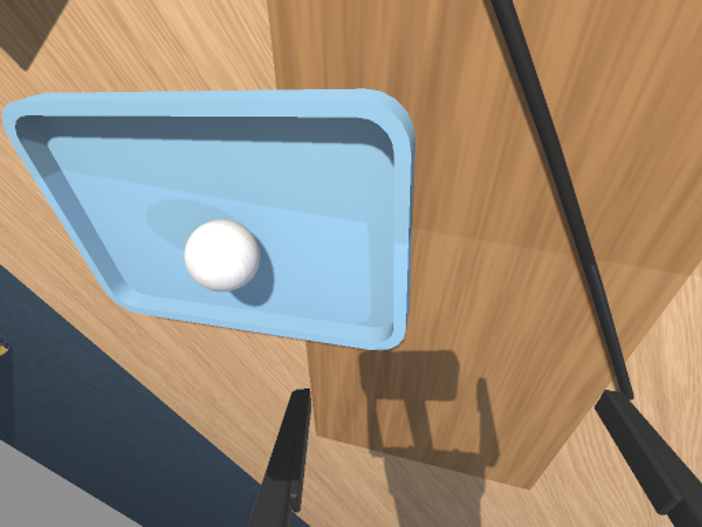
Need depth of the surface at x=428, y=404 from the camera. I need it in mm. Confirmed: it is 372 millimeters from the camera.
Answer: 372 millimeters.
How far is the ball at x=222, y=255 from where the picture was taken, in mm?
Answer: 247 millimeters.
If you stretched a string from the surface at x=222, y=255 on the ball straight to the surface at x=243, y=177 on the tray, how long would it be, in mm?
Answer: 57 millimeters.
